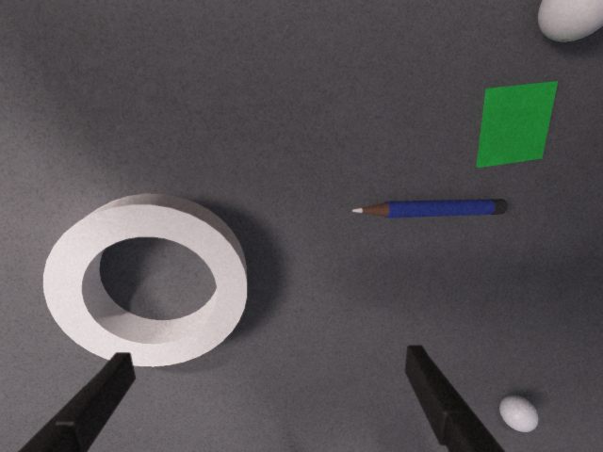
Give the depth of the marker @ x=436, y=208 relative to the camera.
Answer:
about 8.4 in
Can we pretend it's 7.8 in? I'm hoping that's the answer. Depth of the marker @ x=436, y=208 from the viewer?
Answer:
about 8.4 in
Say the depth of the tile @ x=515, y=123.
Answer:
about 8.3 in
